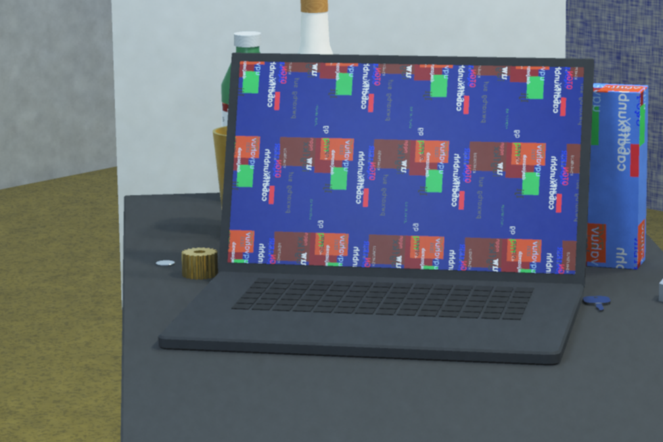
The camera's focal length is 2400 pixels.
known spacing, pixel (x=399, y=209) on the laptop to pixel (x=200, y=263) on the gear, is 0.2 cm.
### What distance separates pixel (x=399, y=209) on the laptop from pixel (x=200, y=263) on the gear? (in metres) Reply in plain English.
It looks closer to 0.2m, so I'd double-check that 0.2 cm.

